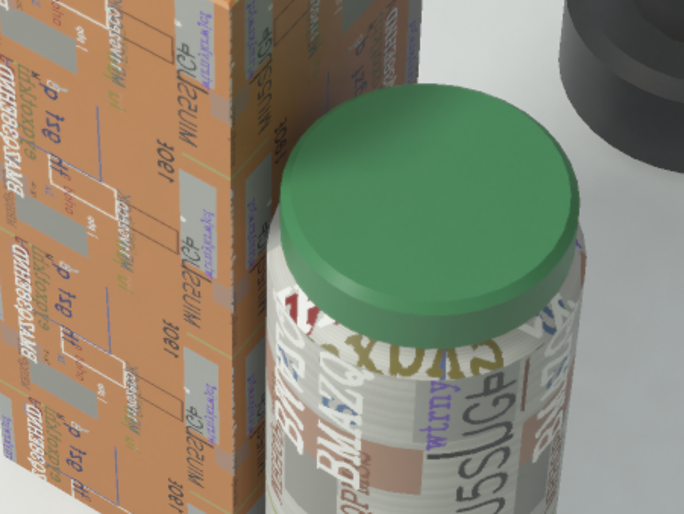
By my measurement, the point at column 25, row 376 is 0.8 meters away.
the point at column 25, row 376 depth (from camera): 0.8 meters
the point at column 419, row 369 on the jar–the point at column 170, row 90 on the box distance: 0.075 meters
